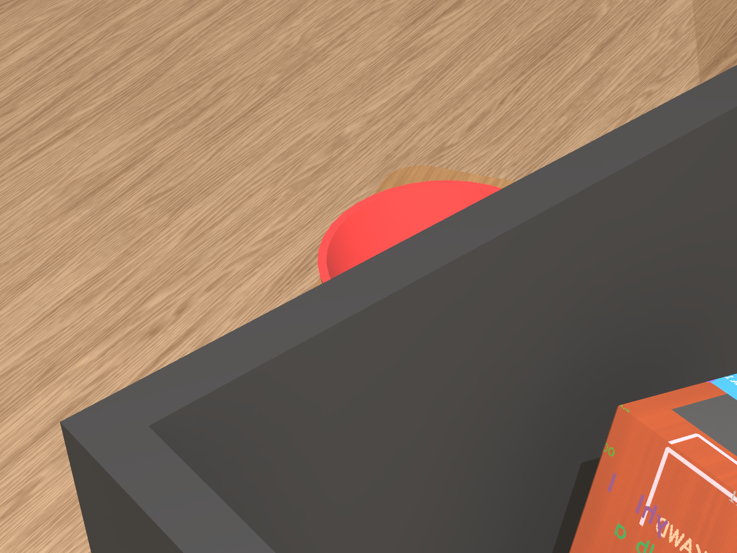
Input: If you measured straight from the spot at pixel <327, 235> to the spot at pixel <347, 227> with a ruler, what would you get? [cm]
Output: I get 1.1 cm.
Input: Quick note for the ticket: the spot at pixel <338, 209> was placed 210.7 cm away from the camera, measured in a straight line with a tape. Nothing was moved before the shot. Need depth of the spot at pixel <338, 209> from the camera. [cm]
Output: You said it's 210.7 cm.
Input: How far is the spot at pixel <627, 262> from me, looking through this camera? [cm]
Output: Depth: 37.1 cm.
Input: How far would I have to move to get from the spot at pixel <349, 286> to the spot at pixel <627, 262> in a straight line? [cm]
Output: Straight line: 7.4 cm.
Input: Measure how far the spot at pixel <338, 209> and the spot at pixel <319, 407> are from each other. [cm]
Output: It comes to 178.2 cm.
